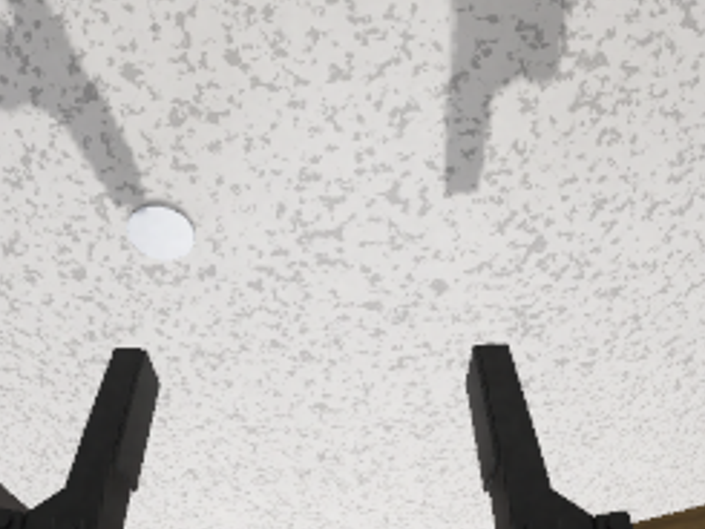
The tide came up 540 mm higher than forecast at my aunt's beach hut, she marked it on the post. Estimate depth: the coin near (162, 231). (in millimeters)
163 mm
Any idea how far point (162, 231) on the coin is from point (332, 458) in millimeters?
143 mm
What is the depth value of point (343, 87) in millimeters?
137 mm
